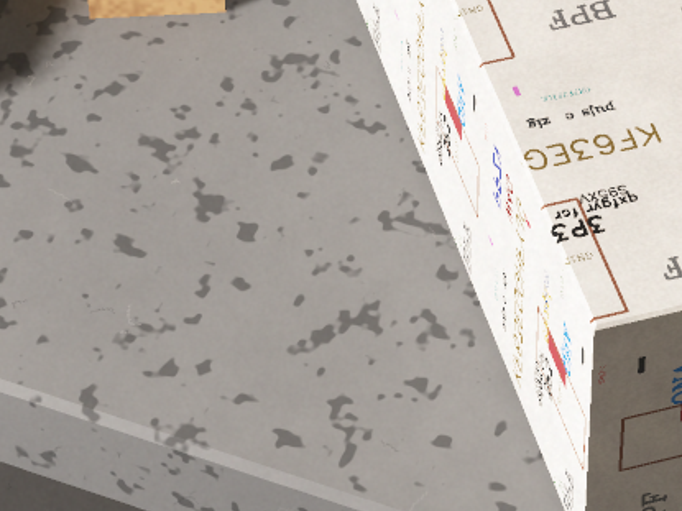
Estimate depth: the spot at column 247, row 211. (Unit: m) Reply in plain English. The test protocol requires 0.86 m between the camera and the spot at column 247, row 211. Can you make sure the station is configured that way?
The depth is 0.78 m.
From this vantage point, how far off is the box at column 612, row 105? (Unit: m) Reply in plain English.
Approximately 0.69 m.
